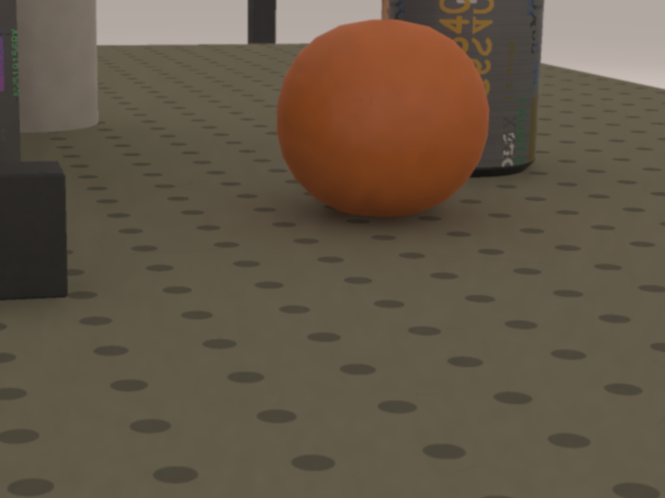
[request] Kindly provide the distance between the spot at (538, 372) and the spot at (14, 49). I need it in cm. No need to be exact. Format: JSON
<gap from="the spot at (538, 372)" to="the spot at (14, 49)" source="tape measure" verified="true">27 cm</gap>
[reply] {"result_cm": 27}
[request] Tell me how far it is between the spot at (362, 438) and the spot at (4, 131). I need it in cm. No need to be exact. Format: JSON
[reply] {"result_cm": 28}
